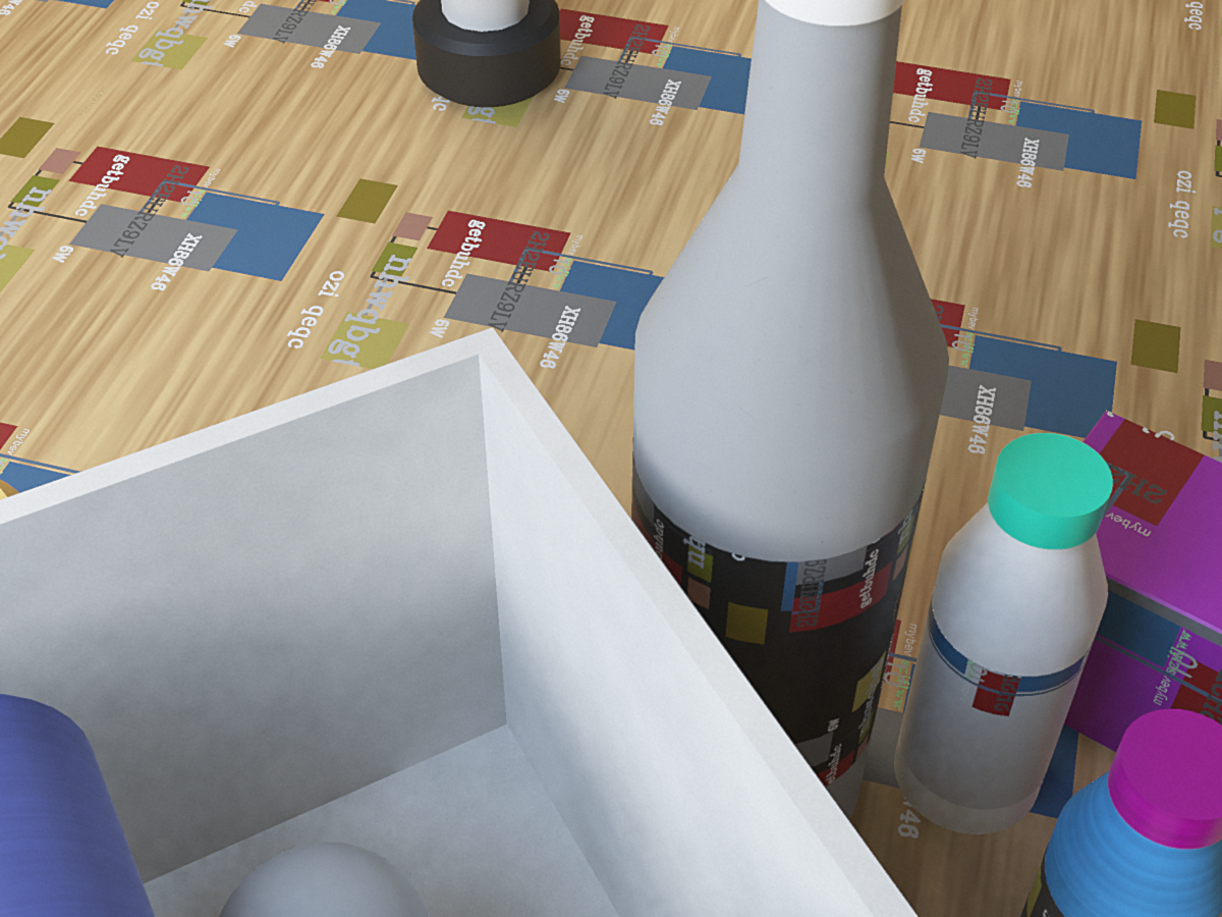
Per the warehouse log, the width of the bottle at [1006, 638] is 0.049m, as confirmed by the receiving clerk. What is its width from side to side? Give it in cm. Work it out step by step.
True size = 4.9 cm (as stated)
No estimate is needed, so the answer is 4.9 cm.
